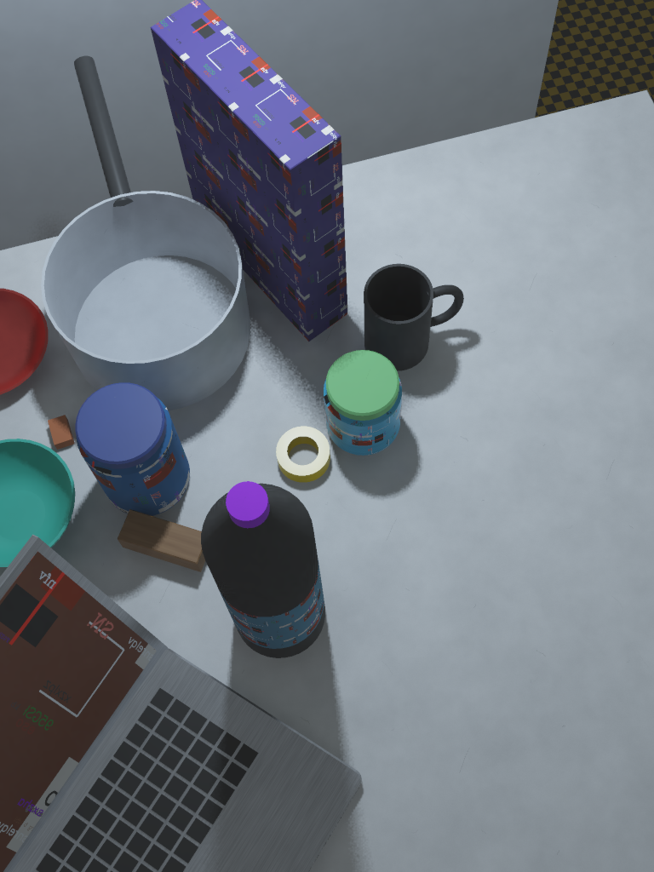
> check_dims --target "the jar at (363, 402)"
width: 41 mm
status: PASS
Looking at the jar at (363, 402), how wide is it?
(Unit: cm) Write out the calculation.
Physical size = 4.1 cm (your figure)
There's nothing to calculate: the width is 4.1 cm.
